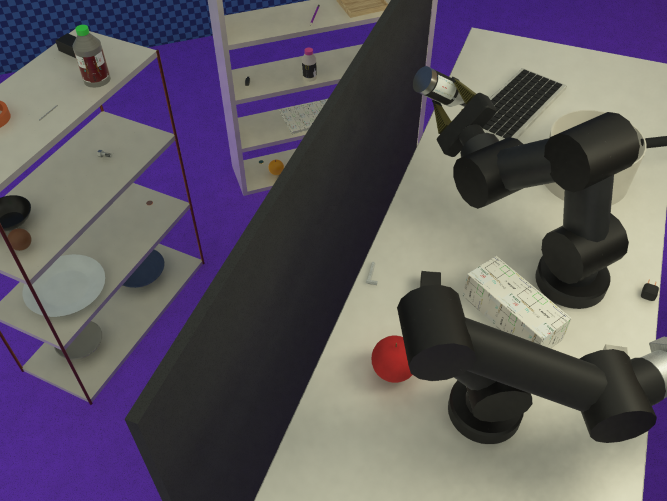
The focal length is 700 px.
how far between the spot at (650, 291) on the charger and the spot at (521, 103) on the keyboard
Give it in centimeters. 62.5
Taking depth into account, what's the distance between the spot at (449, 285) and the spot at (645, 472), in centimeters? 107.6
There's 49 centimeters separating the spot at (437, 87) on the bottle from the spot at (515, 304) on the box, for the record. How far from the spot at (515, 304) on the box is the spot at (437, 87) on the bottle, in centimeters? 49
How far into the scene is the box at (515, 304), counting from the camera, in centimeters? 127
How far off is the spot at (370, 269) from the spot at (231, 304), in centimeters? 36.3
